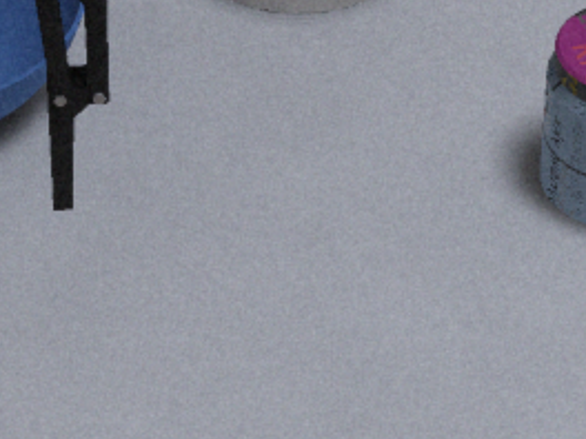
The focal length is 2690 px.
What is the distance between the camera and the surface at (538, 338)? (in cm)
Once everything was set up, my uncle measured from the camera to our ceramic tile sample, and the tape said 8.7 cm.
133.8 cm.

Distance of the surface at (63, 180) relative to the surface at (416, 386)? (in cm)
30.1 cm.

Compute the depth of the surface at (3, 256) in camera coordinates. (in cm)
138.6 cm.

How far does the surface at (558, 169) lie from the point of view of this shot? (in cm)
138.1 cm.

